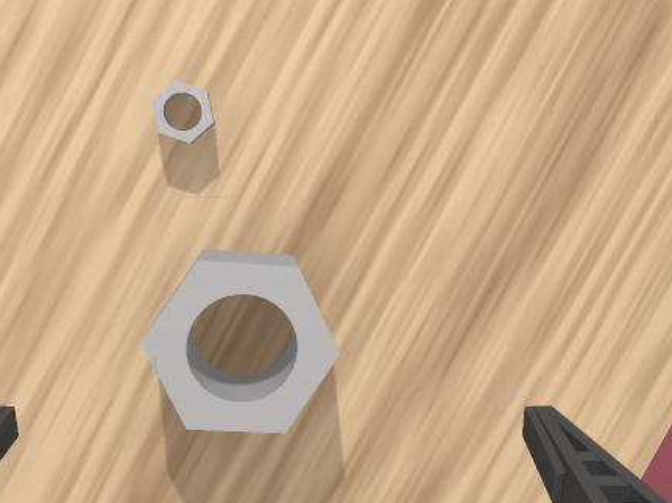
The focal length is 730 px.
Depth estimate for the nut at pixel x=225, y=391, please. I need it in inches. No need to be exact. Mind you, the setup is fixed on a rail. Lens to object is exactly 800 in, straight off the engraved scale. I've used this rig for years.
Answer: Roughly 7 in. The 800 in figure must have the wrong number or unit.
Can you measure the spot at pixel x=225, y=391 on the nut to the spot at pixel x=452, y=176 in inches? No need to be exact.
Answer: 3 in
